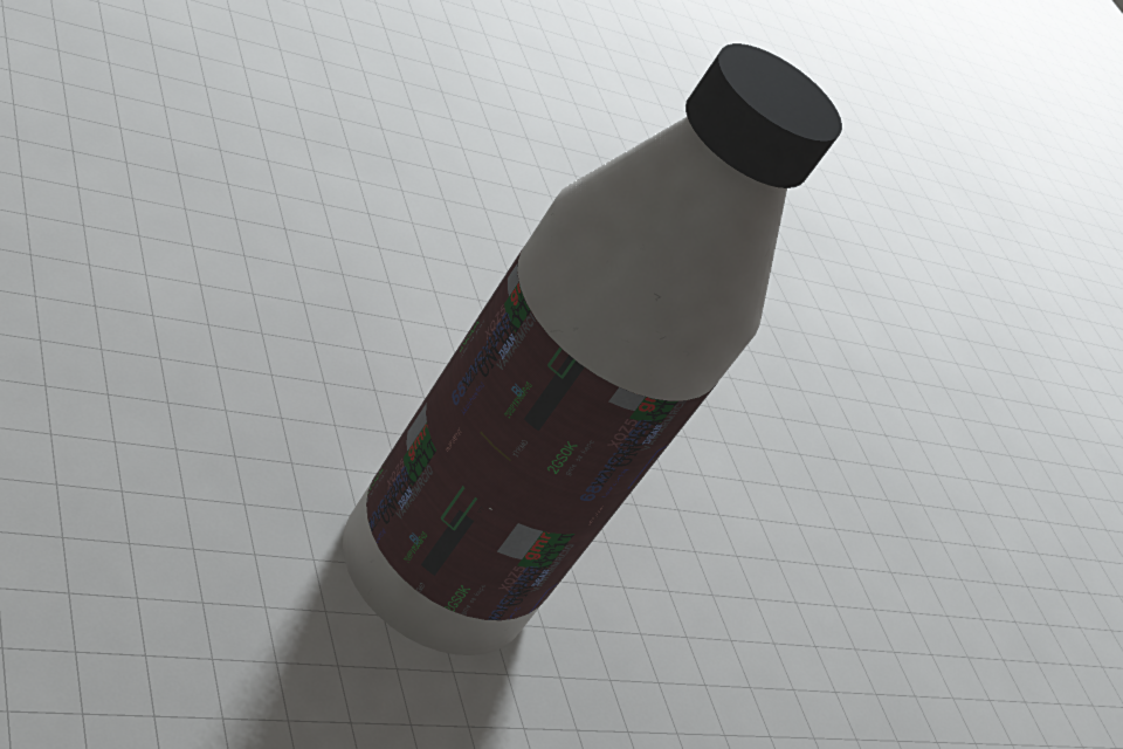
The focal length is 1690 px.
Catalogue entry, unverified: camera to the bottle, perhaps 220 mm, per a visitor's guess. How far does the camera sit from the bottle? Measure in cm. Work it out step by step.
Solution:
Real size: about 5.2 cm
Opposite edges: (505, 277), (687, 420)
Apparent size = sqrt((687 - 505)^2 + (420 - 277)^2) = 231 px
Distance from the camera = focal length * real size / apparent size = 1690 * 5.2 / 231 = 38.0 cm
